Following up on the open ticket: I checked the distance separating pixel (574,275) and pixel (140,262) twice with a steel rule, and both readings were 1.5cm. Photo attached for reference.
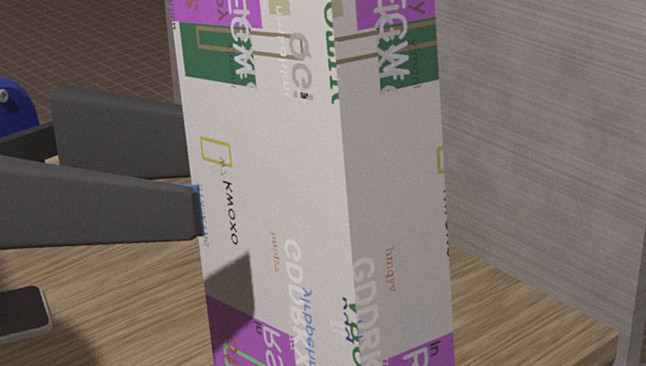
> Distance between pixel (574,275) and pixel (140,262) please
About 39cm, going by the photo. Is 1.5cm a typo?
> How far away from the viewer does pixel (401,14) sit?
The depth is 27.8cm.
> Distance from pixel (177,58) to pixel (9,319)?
That's roughly 60.2cm.
